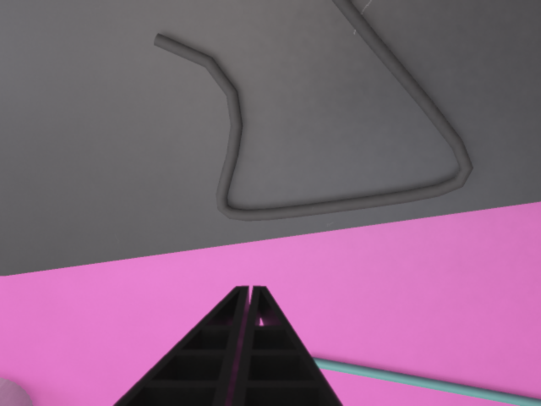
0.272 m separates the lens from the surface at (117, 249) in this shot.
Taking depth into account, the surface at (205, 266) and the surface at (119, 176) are 0.06 m apart.
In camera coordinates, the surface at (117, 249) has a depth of 0.272 m.
